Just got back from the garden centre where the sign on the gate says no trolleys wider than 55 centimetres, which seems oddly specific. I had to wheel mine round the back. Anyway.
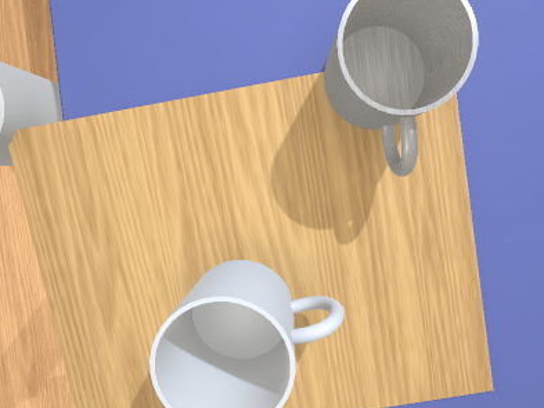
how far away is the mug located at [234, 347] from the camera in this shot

~34.5 centimetres.

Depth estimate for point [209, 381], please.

~30.1 centimetres.

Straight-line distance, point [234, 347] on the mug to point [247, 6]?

~27.3 centimetres.

